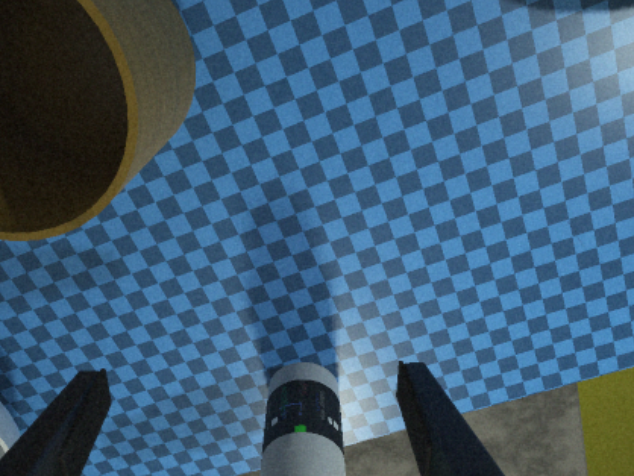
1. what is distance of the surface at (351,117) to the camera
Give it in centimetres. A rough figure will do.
Roughly 24 cm.
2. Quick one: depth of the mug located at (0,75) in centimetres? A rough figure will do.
Roughly 23 cm.
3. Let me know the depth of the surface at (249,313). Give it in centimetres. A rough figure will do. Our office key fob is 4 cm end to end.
Roughly 29 cm.
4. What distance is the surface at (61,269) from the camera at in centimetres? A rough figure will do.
Roughly 27 cm.
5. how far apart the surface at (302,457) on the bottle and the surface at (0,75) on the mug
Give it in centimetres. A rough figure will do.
Roughly 22 cm.
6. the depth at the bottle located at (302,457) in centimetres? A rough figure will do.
Roughly 24 cm.
